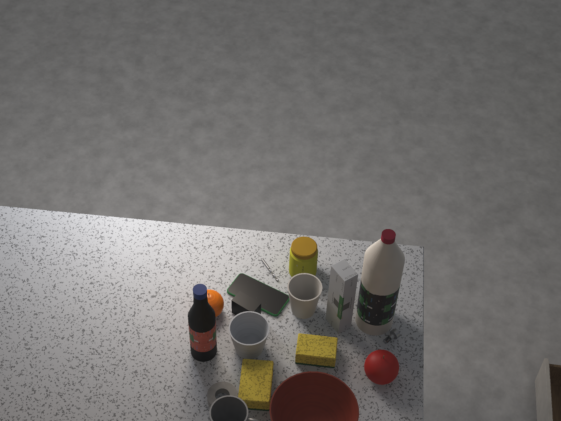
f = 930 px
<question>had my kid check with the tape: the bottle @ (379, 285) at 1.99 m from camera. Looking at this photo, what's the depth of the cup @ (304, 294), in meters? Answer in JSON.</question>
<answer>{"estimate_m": 2.18}</answer>
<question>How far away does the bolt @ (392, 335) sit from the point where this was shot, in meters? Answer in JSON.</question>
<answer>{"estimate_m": 2.11}</answer>
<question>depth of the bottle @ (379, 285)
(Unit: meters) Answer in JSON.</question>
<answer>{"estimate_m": 1.99}</answer>
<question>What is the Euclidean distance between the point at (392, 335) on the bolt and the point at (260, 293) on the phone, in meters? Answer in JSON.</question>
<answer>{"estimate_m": 0.32}</answer>
